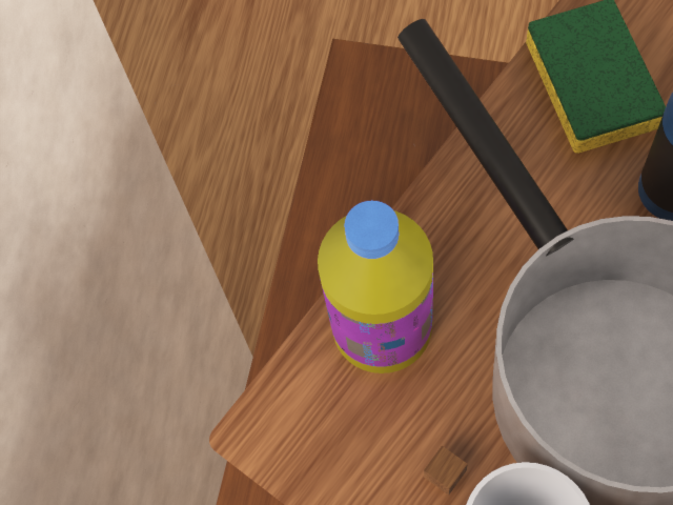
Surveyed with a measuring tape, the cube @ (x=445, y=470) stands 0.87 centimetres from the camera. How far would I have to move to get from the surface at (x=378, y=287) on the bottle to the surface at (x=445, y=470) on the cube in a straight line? around 14.3 centimetres
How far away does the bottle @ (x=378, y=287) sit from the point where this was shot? around 65.7 centimetres
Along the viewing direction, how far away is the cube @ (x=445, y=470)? I think there's been a mix-up: it looks like 72.3 centimetres, not 0.87 centimetres.
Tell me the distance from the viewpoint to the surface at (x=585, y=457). around 73.6 centimetres
